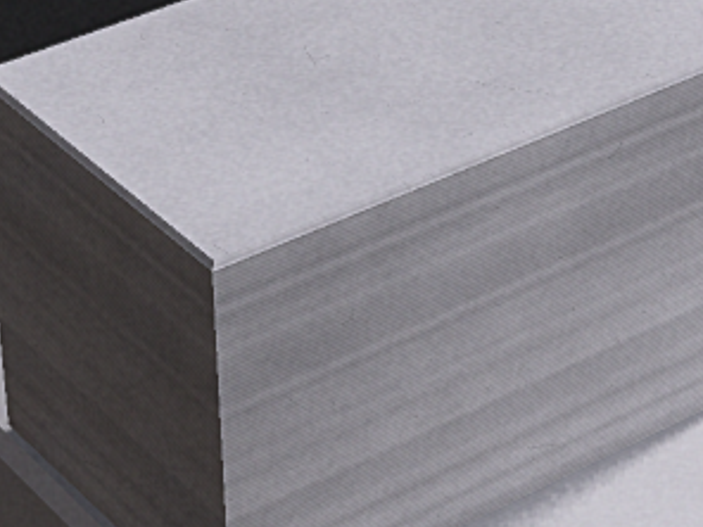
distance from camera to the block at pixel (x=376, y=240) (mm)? 352 mm
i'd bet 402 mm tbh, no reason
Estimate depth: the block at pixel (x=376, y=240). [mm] 352 mm
